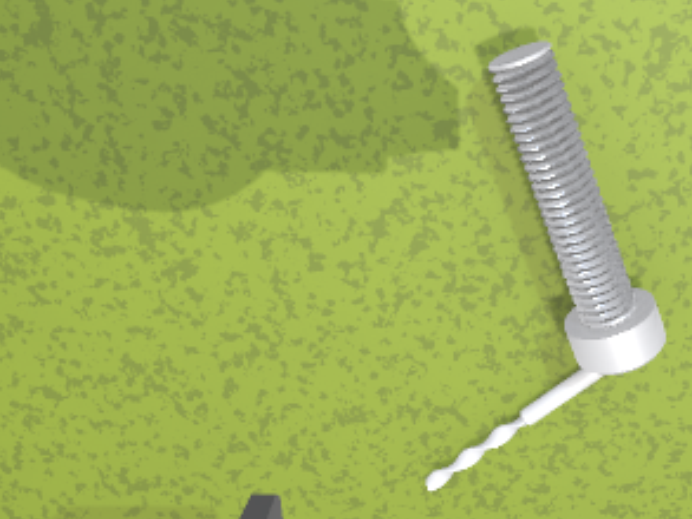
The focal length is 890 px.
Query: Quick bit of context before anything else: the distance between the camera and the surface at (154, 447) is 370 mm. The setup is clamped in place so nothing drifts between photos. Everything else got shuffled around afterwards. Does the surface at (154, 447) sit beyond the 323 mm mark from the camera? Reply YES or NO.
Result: YES
